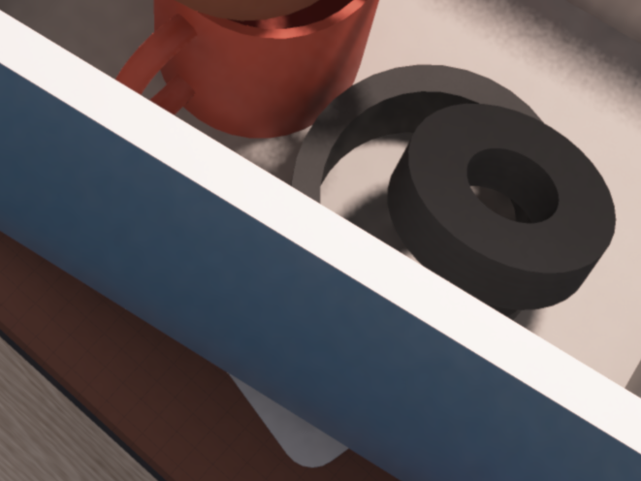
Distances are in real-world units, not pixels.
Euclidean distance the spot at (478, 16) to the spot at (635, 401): 28.3 centimeters
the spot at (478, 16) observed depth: 71.2 centimeters
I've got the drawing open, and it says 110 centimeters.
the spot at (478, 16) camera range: 110 centimeters
